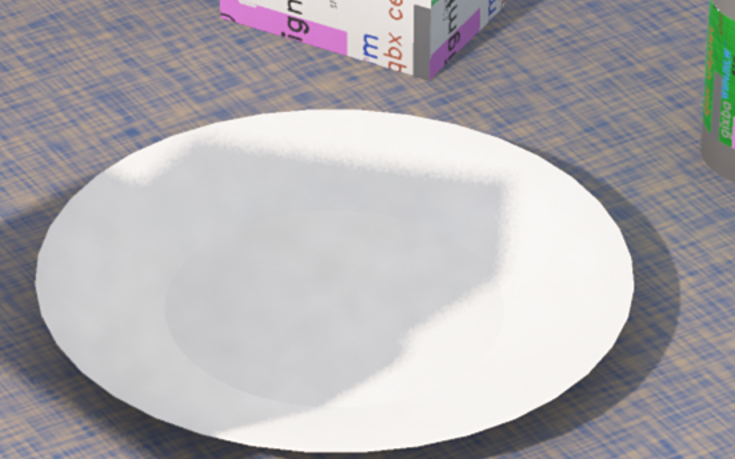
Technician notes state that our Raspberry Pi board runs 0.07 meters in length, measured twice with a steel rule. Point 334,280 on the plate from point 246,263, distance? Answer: 0.03 meters
